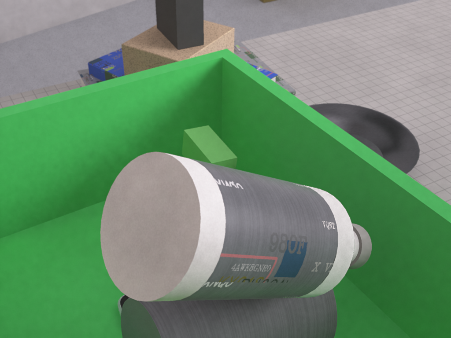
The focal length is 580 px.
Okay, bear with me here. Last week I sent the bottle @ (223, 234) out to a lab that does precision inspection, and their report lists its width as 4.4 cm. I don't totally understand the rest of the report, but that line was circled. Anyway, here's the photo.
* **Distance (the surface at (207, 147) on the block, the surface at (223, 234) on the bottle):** 16.9 cm
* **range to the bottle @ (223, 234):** 17.2 cm
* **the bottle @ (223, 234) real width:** 4.4 cm
